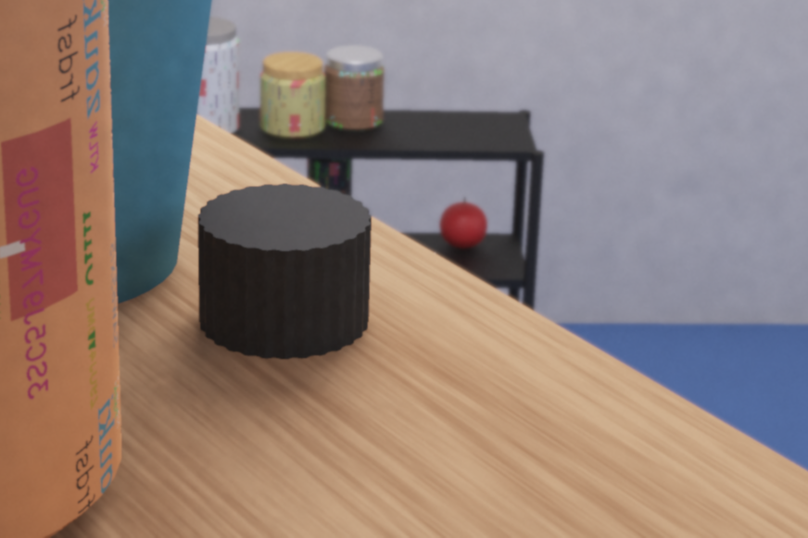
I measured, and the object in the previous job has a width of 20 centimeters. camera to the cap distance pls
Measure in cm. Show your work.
Physical size ~ 3.6 cm
Opposite edges: (198, 271), (370, 271)
Size in pixels = 370 - 198 = 172 px
Focal length ~ 1830 px
Depth = focal length * physical size / size in pixels = 1830 * 3.6 / 172 = 38.3 cm
